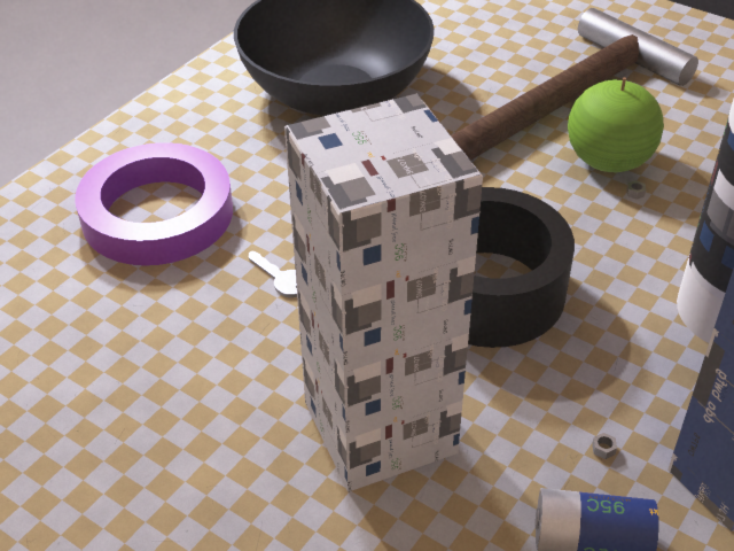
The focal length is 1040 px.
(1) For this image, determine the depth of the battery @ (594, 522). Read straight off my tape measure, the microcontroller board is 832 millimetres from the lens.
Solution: ~547 millimetres
